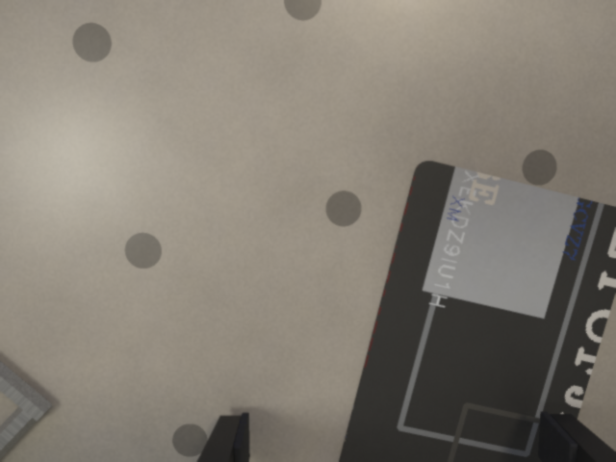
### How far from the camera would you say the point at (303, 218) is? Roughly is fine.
13 centimetres

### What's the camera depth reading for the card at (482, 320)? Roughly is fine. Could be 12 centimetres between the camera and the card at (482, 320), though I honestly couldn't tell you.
13 centimetres

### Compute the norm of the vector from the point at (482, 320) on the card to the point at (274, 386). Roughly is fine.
5 centimetres

